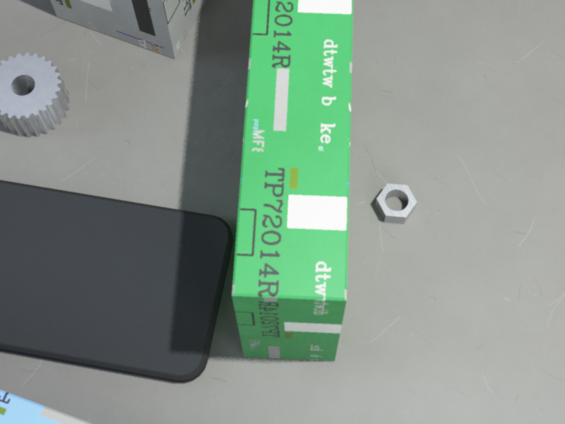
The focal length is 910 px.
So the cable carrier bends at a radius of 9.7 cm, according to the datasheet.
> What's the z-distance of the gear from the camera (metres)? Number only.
0.426
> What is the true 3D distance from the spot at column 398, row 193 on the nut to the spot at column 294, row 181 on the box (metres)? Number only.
0.105
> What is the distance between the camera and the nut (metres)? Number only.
0.421
